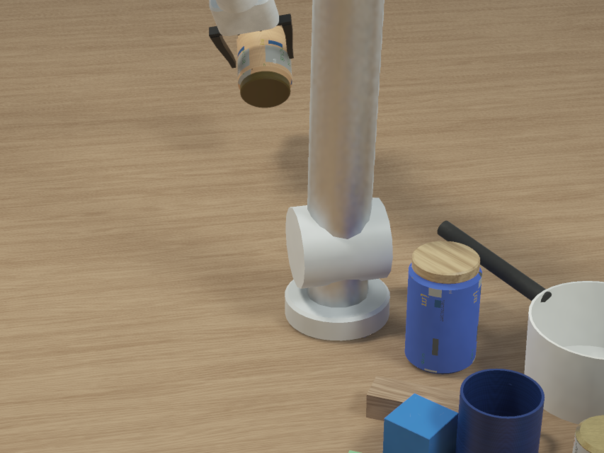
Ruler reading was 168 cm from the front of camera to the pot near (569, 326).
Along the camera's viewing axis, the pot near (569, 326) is 168 cm out.
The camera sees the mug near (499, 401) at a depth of 147 cm.
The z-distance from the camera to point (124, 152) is 229 cm.
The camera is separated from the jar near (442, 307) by 158 cm.
